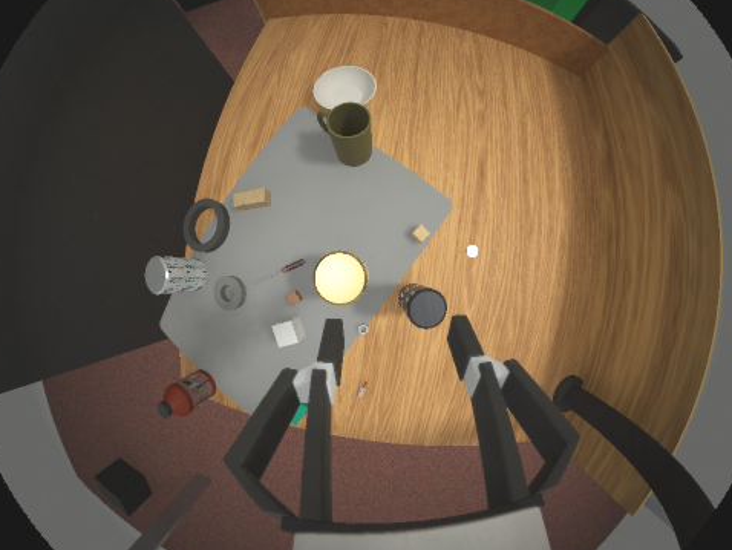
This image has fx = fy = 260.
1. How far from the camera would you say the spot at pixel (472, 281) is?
17.7 inches
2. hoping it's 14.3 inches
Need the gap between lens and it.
17.7 inches
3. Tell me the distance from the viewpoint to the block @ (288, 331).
16.2 inches
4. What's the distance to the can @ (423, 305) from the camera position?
12.6 inches
